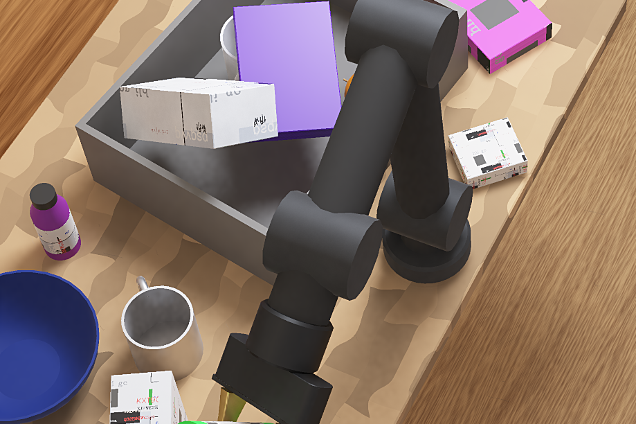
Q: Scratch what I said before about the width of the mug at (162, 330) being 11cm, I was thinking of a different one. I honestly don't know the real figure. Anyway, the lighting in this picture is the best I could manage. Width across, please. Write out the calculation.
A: Distance ≈ 201.5 cm
Edges: (126, 339), (195, 316)
Apparent size = sqrt((195 - 126)^2 + (339 - 316)^2) = 73 px
Focal length ≈ 1730 px
Actual size = distance * apparent size / focal length = 201.5 * 73 / 1730 = 8.5 cm
